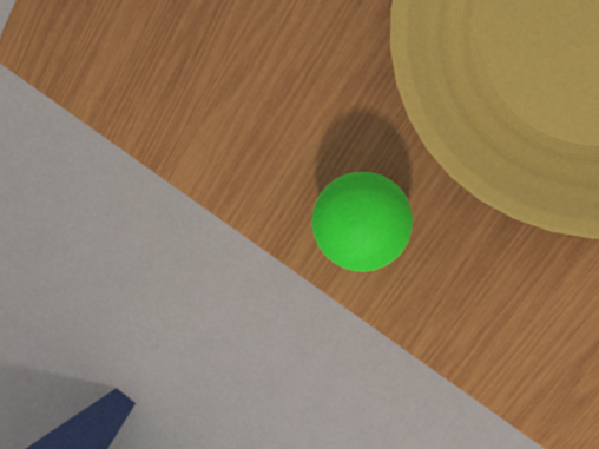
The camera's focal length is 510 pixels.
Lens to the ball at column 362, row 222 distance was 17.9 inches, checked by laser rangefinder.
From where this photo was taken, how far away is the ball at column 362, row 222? 17.9 inches.
